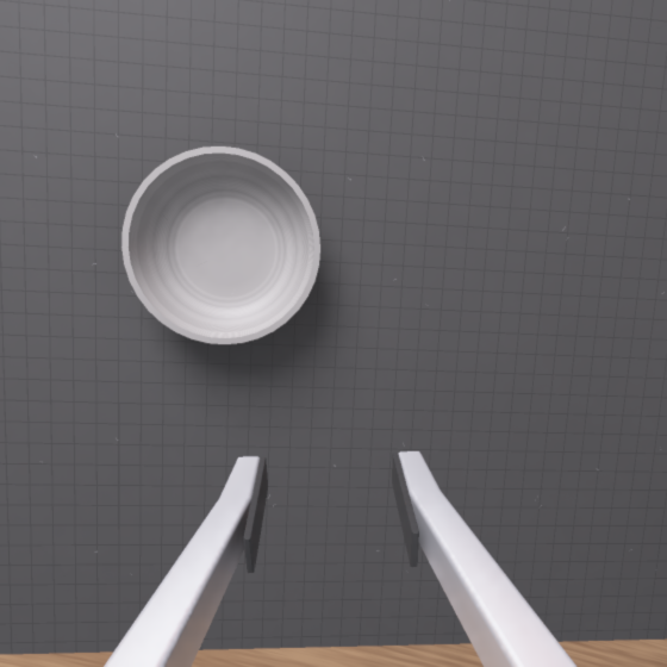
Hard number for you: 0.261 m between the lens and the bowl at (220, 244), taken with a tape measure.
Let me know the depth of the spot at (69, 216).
Roughly 0.256 m
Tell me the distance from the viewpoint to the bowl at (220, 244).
0.261 m
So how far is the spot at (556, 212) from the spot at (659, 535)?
Roughly 0.22 m
